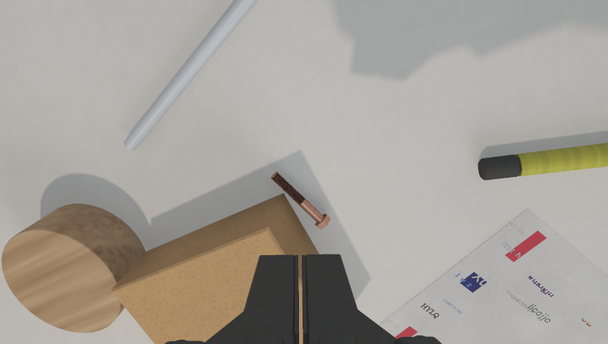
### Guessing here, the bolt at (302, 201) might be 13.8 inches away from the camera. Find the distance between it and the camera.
6 inches

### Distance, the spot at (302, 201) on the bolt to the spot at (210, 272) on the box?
1.8 inches

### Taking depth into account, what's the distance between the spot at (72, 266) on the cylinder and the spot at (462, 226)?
6.5 inches

